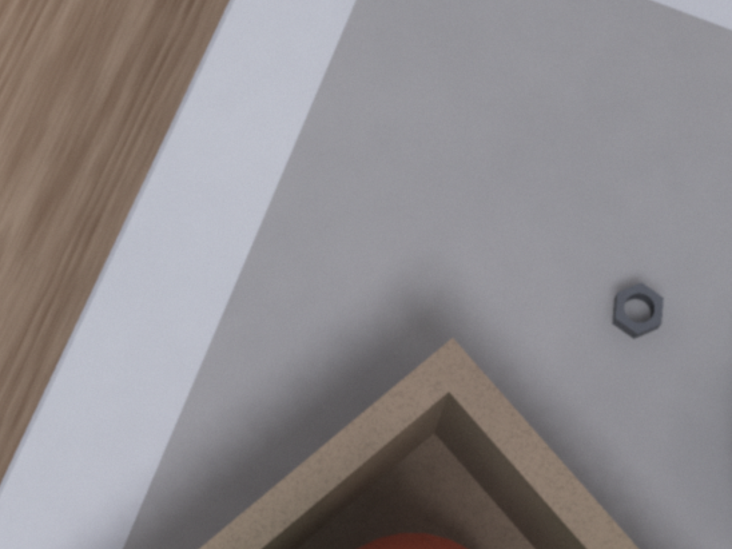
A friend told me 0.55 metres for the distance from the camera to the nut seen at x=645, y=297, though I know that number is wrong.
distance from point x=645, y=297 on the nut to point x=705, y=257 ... 0.029 metres
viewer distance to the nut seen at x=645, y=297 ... 0.732 metres
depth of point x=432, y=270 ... 0.739 metres
